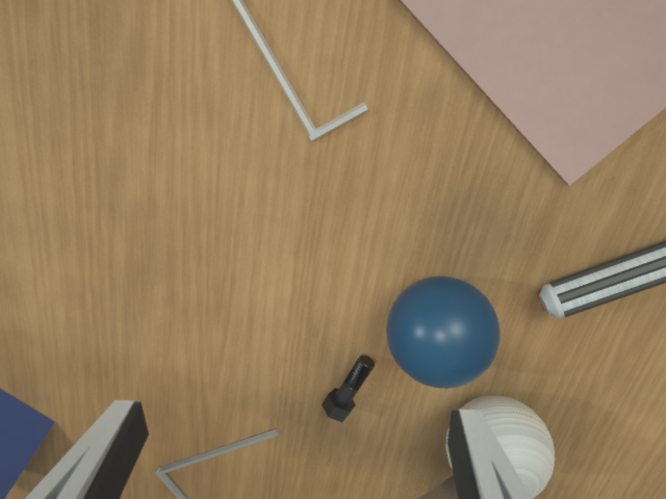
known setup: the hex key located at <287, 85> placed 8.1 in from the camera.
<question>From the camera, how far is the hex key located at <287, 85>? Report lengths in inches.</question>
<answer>8.1</answer>
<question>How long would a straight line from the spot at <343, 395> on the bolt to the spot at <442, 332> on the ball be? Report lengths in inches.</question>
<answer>3.3</answer>
